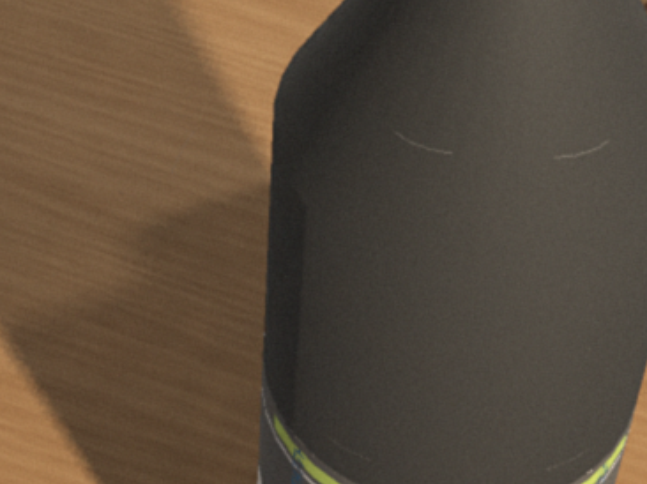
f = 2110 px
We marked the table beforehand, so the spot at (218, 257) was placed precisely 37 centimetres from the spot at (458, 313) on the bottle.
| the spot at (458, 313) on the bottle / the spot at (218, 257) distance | 37 centimetres |
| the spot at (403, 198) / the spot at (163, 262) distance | 38 centimetres |
